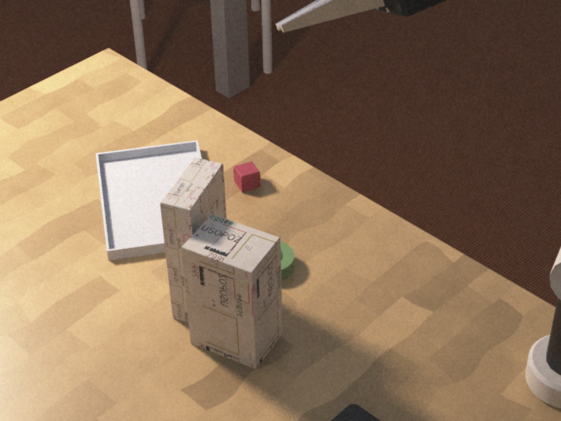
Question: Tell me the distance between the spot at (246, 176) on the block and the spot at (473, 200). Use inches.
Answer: 59.5 inches

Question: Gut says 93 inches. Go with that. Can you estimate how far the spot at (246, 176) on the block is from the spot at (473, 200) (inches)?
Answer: 59.5 inches

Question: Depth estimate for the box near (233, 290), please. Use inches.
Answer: 48.3 inches

